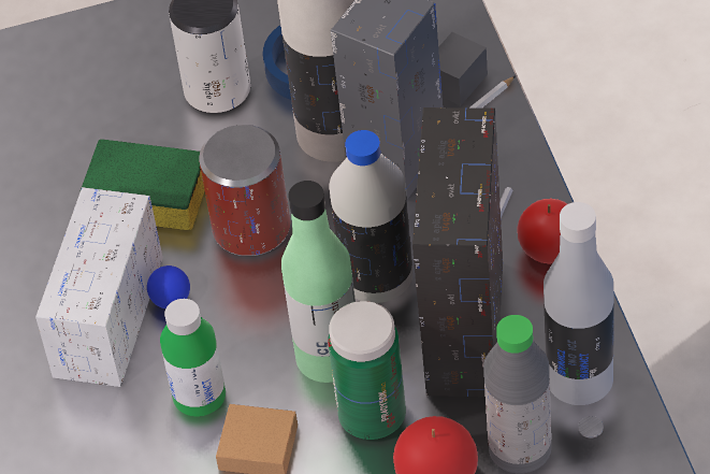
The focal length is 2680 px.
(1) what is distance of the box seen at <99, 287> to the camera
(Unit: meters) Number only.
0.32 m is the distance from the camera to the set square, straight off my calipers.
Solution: 2.37
